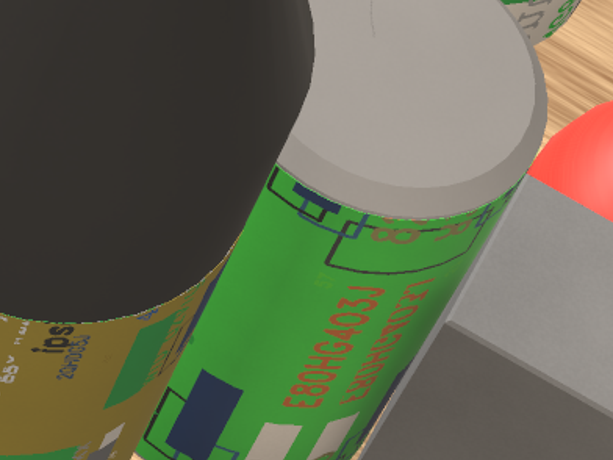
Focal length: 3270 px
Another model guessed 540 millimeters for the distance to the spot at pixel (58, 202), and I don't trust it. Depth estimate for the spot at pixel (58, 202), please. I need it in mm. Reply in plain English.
509 millimeters or so.

